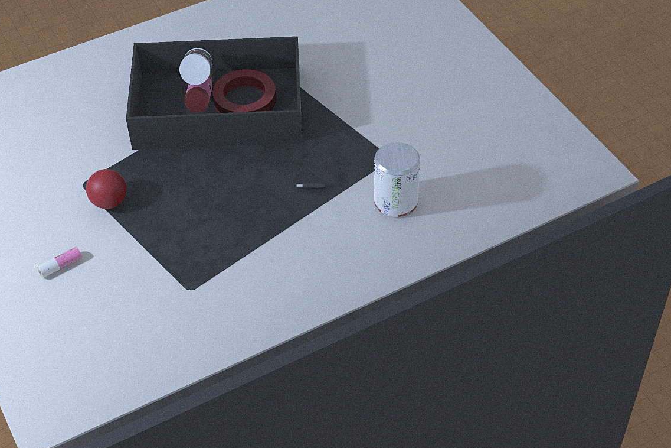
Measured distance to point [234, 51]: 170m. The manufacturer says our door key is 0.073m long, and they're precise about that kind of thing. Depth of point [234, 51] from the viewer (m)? Roughly 2.18m. The 170m figure must have the wrong number or unit.
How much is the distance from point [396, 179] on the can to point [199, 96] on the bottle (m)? 0.4m
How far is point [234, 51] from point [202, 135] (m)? 0.2m
